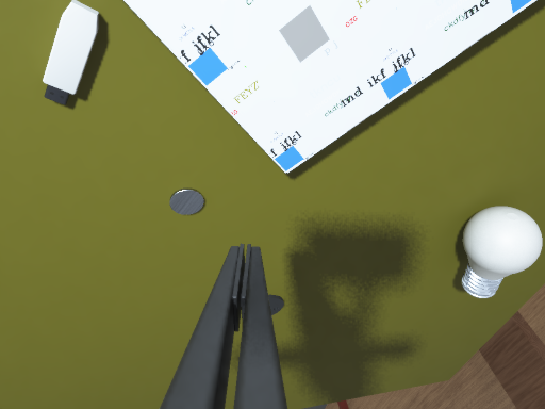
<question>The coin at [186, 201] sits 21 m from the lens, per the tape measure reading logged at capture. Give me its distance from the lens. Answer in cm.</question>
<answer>It looks closer to 20.8 cm, so I'd double-check that 21 m.</answer>
